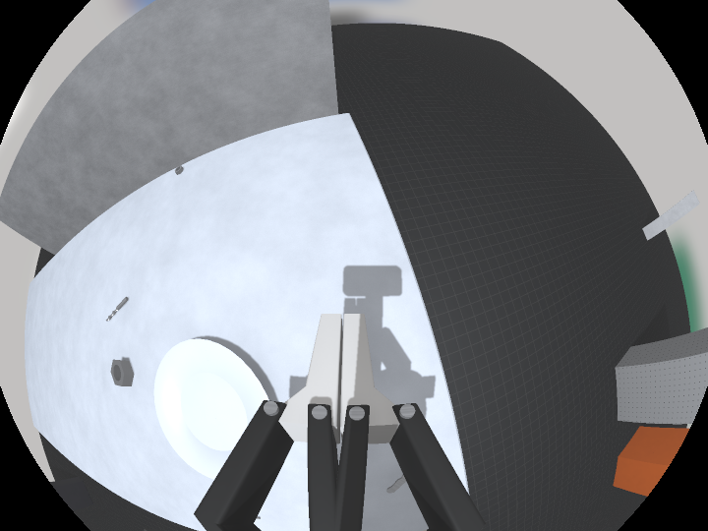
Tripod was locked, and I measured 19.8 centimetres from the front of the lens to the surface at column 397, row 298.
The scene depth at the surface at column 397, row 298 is 19.8 centimetres.
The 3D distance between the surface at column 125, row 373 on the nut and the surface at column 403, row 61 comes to 266.9 centimetres.
